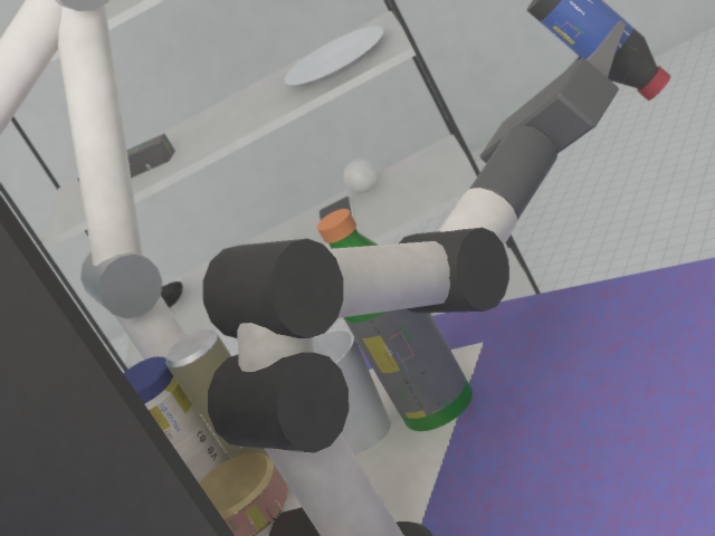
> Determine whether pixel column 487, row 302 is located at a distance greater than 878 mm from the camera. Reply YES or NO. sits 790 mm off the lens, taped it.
NO
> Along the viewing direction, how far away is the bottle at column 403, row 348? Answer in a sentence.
The camera sees the bottle at column 403, row 348 at a depth of 842 mm.
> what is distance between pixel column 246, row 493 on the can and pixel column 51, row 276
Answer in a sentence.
From pixel column 246, row 493 on the can to pixel column 51, row 276 it is 448 mm.
